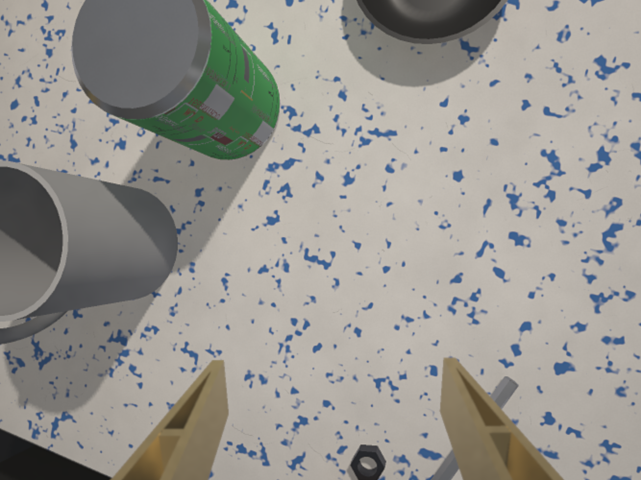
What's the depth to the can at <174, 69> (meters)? 0.213 m or so.
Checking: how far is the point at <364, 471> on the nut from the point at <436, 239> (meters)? Approximately 0.156 m.
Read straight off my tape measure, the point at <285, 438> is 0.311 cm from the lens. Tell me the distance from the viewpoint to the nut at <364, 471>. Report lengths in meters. Somewhere near 0.293 m.
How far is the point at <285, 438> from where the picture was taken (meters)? I think there's been a mix-up: it looks like 0.311 m, not 0.311 cm.
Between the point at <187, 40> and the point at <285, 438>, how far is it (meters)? Roughly 0.249 m.
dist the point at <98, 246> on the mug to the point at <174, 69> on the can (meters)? Approximately 0.105 m.
